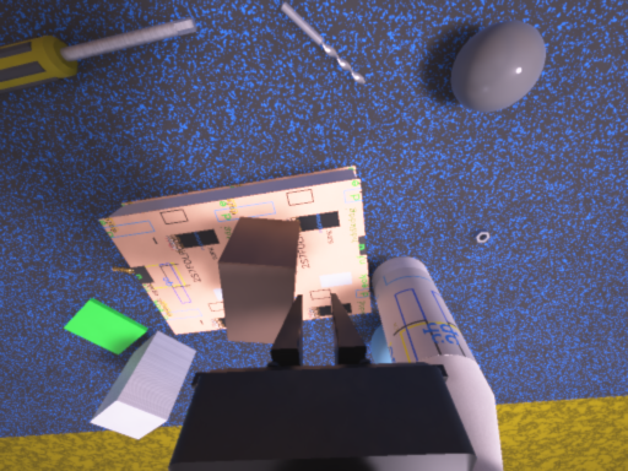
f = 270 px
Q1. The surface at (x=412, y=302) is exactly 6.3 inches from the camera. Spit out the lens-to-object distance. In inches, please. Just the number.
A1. 6.3

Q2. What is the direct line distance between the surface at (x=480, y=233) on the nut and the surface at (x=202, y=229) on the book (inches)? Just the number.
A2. 6.9

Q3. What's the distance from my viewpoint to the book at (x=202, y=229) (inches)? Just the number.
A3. 6.3

